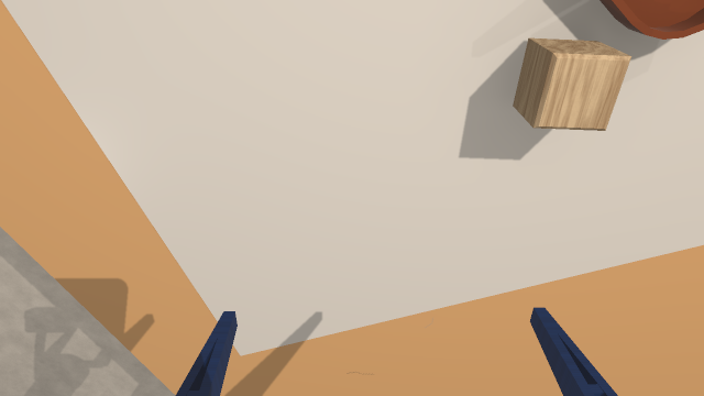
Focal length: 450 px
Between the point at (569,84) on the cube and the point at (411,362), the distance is 16.8 centimeters.
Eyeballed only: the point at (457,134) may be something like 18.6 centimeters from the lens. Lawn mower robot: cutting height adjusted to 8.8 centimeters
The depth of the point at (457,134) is 18.1 centimeters.
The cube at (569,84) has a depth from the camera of 14.5 centimeters.
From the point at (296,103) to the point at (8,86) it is 10.8 centimeters.
